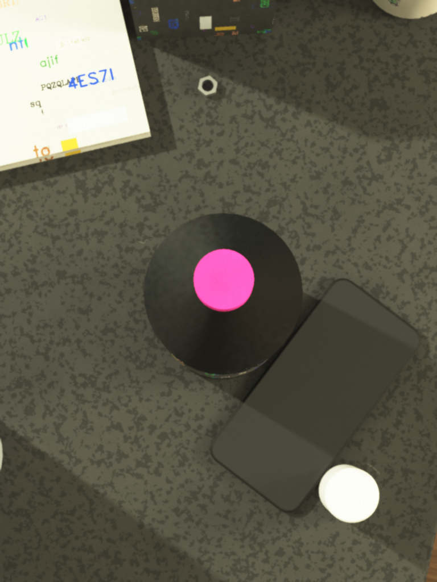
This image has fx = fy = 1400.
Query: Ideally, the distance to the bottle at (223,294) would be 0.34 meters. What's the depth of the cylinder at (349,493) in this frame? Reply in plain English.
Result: Somewhere near 0.936 meters.
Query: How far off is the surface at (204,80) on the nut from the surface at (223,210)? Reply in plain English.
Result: It's about 0.095 meters.
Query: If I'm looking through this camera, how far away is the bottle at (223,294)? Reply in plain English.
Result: 0.694 meters or so.
